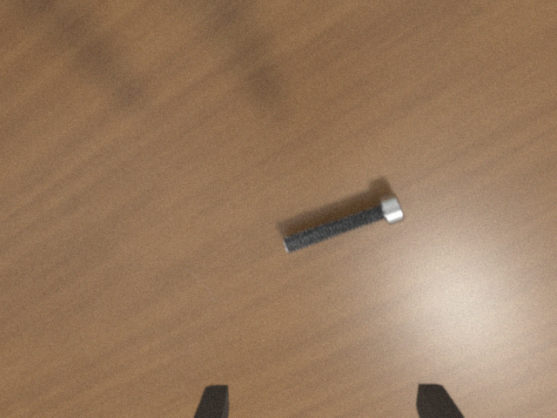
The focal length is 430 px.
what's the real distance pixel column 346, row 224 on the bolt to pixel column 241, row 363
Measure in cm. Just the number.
9.2

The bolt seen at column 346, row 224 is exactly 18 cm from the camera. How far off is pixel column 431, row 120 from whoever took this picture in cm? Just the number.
17.4

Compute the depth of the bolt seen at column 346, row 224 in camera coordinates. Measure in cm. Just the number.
18

